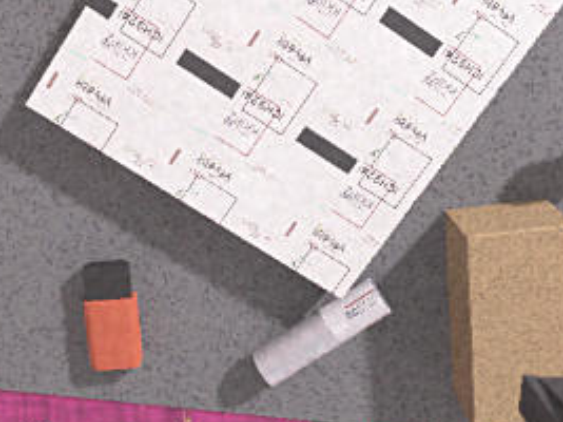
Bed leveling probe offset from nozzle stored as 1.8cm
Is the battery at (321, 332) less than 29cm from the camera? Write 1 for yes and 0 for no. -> 0
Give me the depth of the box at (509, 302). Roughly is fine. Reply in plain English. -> The camera sees the box at (509, 302) at a depth of 39cm.
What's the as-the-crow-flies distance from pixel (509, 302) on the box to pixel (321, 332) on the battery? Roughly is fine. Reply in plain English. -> Measured point to point, pixel (509, 302) on the box and pixel (321, 332) on the battery are 8cm apart.
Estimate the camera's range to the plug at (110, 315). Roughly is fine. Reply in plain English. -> The distance between the lens and the plug at (110, 315) is 40cm.
